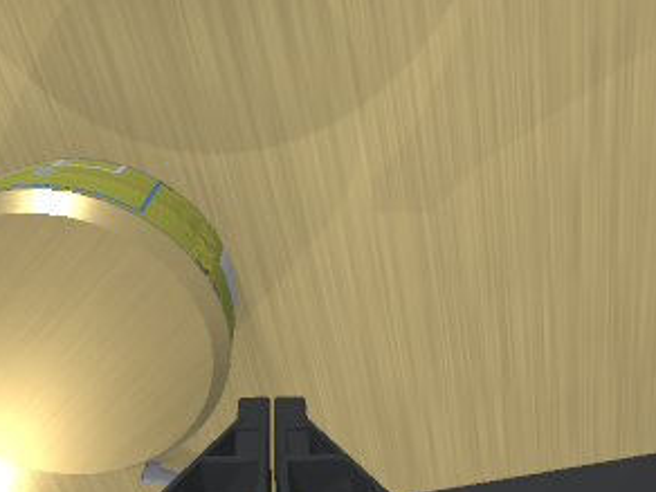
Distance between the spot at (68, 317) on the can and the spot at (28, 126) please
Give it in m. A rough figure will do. 0.05 metres
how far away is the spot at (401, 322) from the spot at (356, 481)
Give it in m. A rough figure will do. 0.07 metres
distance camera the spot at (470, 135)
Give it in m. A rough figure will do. 0.15 metres
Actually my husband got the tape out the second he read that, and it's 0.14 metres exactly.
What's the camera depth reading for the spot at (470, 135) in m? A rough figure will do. 0.14 metres
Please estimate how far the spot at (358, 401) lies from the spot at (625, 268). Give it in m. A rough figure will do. 0.09 metres
